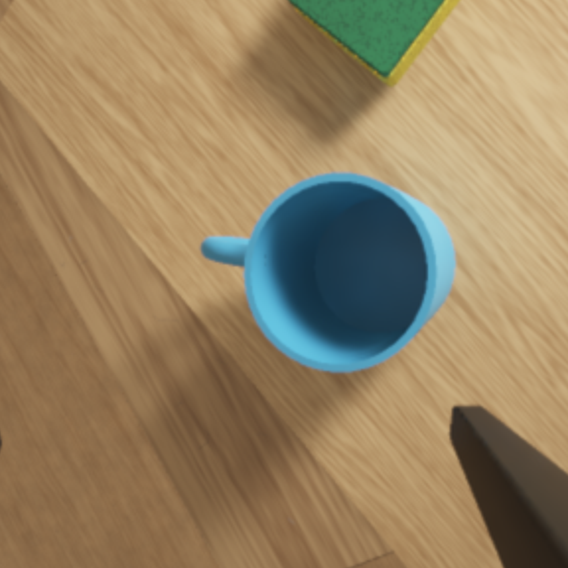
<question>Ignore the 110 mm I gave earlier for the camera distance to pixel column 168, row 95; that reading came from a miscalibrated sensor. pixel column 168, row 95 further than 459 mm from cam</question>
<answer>Nope.</answer>
